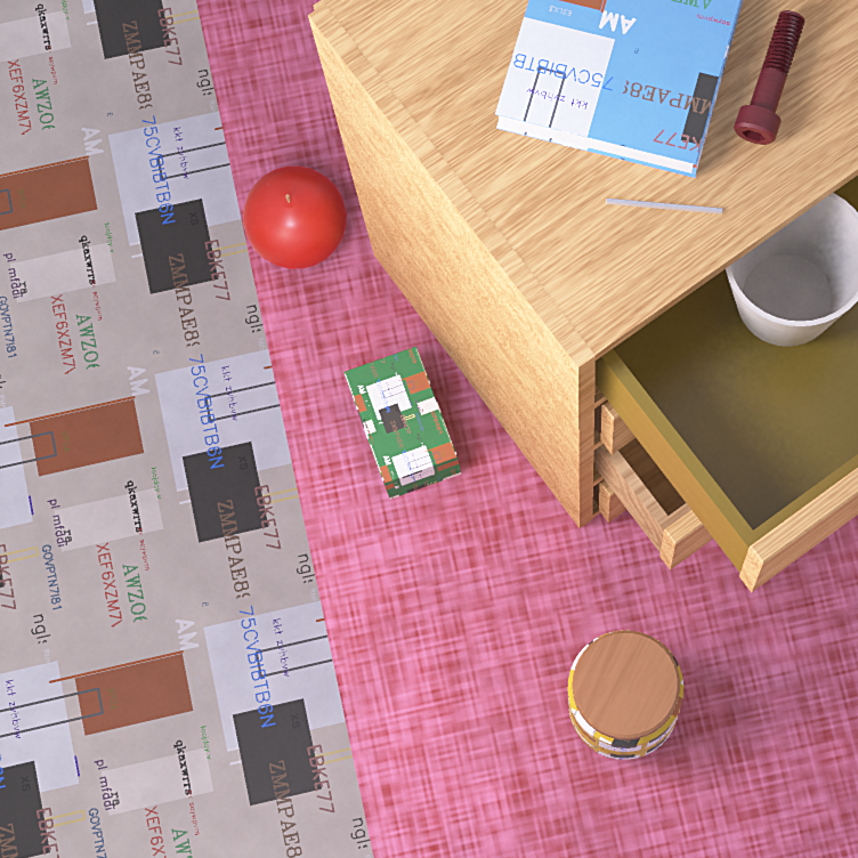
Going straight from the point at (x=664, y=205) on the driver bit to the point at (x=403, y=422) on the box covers 0.41 m.
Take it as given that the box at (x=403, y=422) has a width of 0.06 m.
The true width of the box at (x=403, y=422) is 0.06 m.
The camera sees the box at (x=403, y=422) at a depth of 1.78 m.
